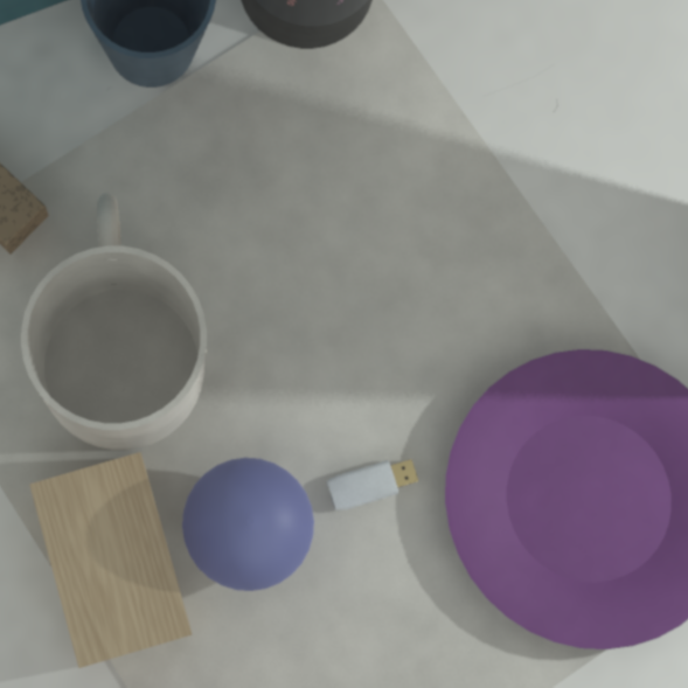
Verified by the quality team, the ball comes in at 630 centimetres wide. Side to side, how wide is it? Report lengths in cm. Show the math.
630 centimetres can't be right, so I'll go by the picture.
Depth ≈ 88.5 cm
Edges: (182, 524), (313, 524)
Span in pixels = 313 - 182 = 131 px
Focal length ≈ 1790 px
Real span = depth · span in pixels / focal length = 88.5 · 131 / 1790 = 6.5 cm
